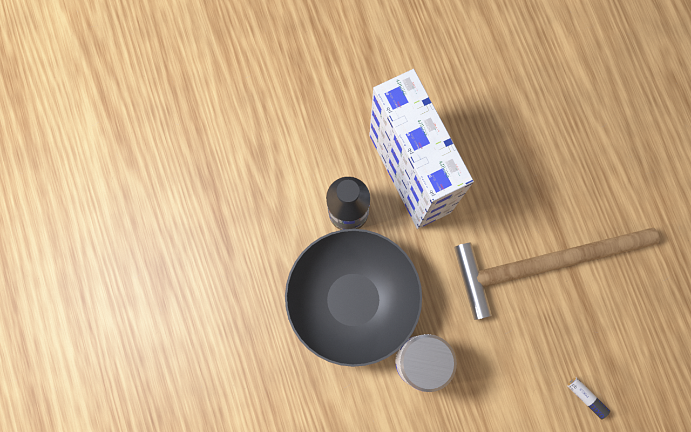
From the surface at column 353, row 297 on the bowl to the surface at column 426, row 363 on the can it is 6.7 in.
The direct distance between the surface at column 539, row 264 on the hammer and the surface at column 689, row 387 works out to 10.9 in.
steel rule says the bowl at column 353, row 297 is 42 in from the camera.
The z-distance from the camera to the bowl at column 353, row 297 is 42 in.
